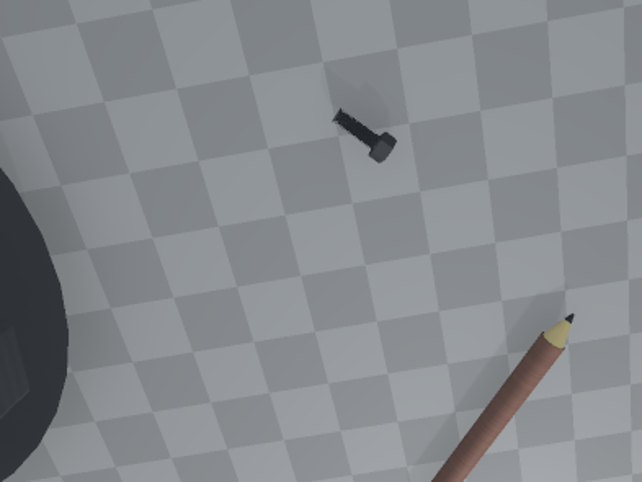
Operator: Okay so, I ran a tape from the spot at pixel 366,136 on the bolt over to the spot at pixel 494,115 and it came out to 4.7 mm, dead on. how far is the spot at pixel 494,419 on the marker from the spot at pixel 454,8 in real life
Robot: 16.4cm
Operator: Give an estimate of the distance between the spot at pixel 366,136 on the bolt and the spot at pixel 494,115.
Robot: About 4.7cm, going by the photo. Is 4.7 mm a typo?
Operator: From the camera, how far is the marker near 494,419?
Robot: 22.4cm
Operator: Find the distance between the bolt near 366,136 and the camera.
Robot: 18.9cm
